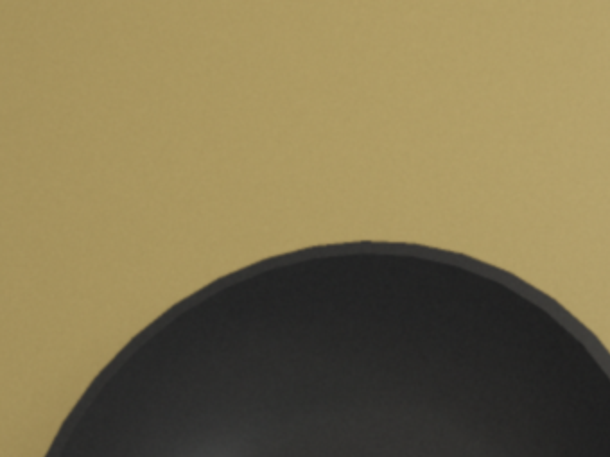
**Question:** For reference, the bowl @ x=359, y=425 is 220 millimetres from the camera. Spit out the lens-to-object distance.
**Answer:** 220 millimetres

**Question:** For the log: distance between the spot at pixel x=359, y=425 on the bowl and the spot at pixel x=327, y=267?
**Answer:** 35 millimetres

